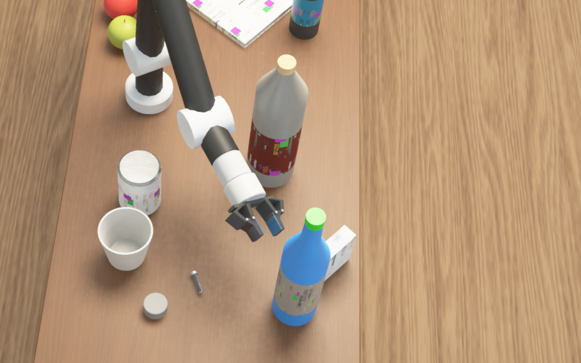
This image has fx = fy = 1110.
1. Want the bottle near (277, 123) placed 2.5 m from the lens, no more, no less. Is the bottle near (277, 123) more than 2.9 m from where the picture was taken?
No
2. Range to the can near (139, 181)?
1.9 m
